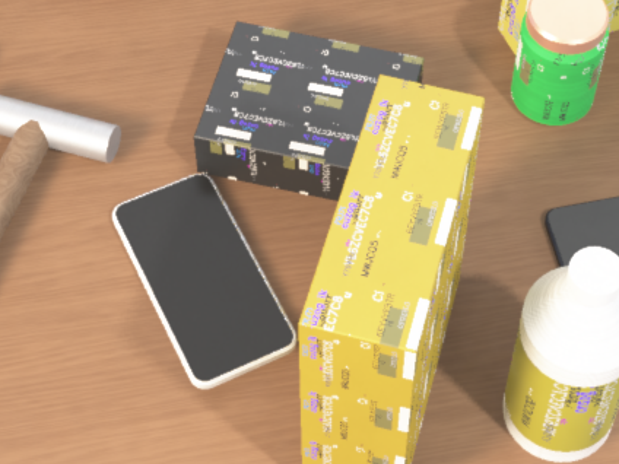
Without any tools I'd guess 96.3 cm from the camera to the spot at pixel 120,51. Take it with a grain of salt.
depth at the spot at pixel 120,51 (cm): 113.4
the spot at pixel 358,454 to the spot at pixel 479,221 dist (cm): 22.5
